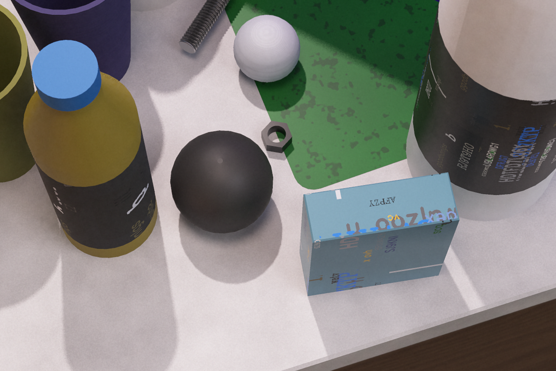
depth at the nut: 759mm
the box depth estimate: 646mm
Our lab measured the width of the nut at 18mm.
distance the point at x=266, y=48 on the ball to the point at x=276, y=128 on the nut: 48mm
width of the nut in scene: 18mm
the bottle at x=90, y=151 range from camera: 598mm
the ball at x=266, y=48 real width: 38mm
